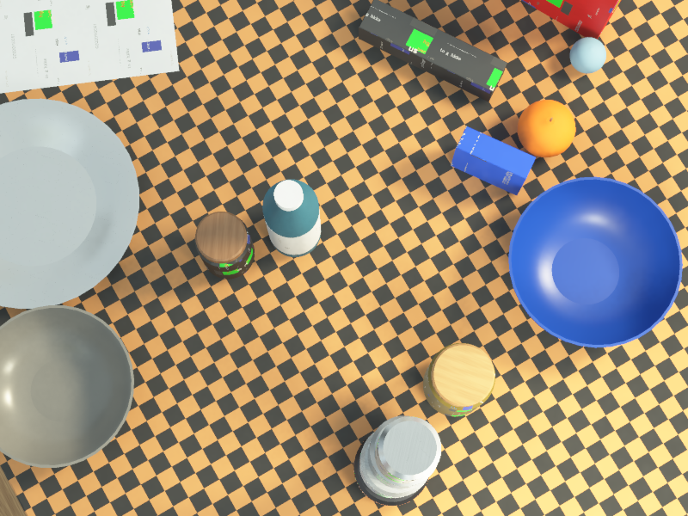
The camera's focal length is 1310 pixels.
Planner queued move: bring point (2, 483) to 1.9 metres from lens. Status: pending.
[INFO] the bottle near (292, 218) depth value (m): 1.38
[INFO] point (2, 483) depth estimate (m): 2.17
